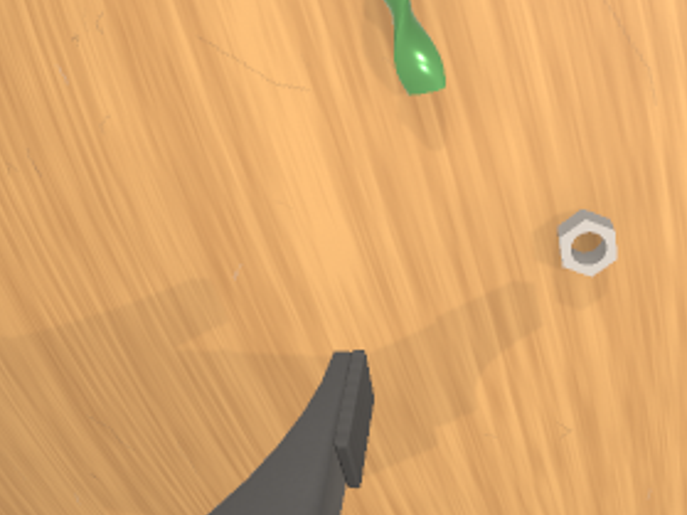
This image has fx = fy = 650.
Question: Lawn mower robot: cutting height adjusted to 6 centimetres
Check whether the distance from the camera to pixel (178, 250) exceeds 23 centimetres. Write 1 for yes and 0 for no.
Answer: 0

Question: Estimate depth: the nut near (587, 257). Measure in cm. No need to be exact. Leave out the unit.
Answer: 14

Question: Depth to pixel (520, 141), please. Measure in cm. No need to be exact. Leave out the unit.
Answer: 14

